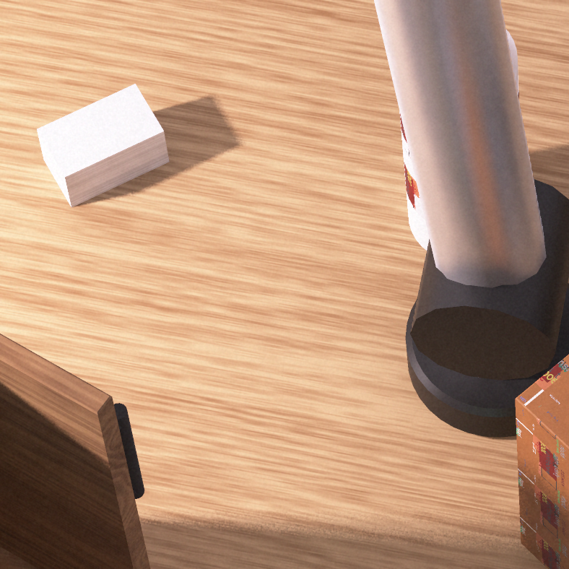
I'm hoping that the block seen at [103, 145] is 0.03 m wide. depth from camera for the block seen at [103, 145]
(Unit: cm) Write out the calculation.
True size ≈ 7.8 cm
Opposite edges: (50, 170), (157, 120)
Apparent size = √((157 − 50)² + (170 − 120)²) = 118 px
Focal length ≈ 3980 px
Distance from the camera = focal length × true size ÷ apparent size = 3980 × 7.8 ÷ 118 = 263.1 cm
